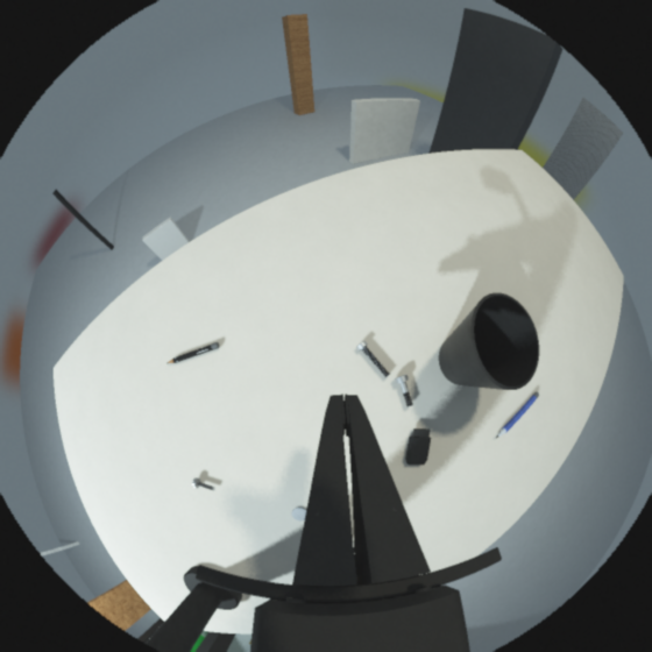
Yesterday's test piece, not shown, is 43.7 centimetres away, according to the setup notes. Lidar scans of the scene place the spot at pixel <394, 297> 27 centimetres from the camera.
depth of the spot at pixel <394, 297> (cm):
27
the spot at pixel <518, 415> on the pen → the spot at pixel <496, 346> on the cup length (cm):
10.8
